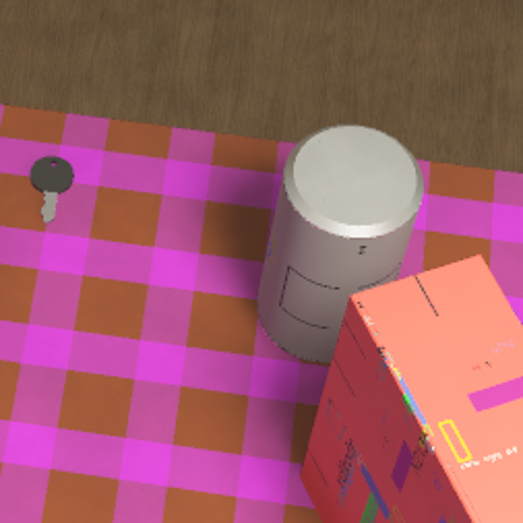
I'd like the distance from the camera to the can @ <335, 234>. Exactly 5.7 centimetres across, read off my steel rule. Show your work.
True span = 5.7 cm (your figure)
Edge pixels: (272, 227), (402, 260)
Span in pixels = √((402 - 272)² + (260 - 227)²) = 134 px
Focal length ≈ 2150 px
Depth = focal length · true span / span in pixels = 2150 · 5.7 / 134 = 91.5 cm
